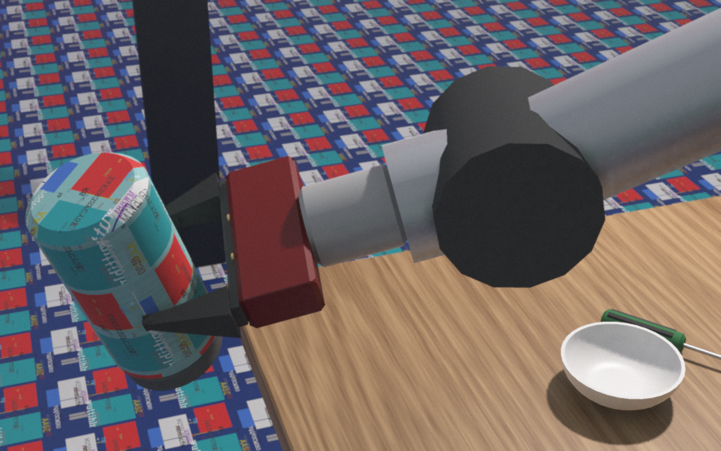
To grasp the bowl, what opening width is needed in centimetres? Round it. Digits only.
10

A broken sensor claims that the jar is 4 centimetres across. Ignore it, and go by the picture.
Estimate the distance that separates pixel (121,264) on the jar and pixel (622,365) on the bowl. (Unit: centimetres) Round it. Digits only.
50

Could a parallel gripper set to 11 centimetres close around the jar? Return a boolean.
True

